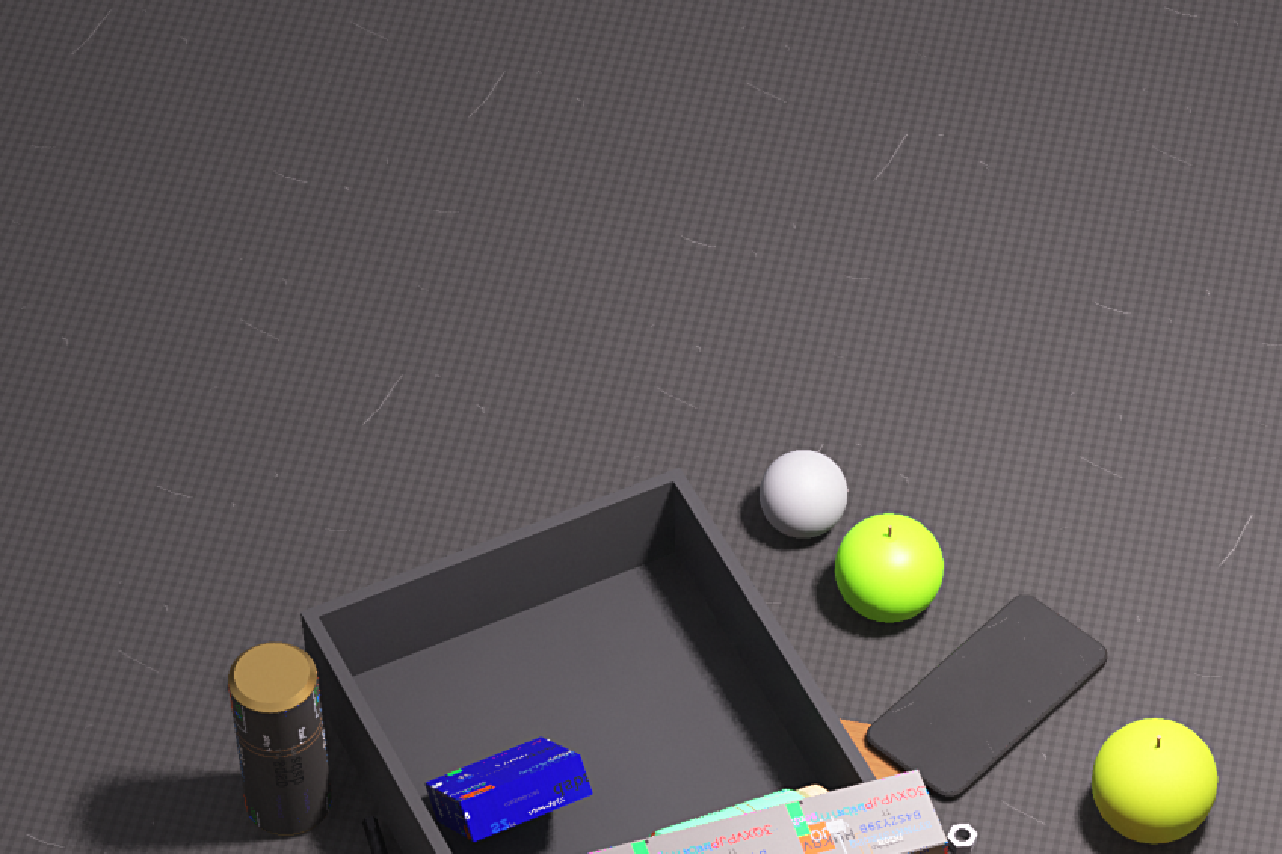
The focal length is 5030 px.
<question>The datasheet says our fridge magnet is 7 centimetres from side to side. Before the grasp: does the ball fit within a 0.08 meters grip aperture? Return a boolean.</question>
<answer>True</answer>
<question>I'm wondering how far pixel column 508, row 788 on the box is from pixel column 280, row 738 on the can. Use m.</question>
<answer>0.14</answer>
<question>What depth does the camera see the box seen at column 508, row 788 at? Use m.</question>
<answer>3.03</answer>
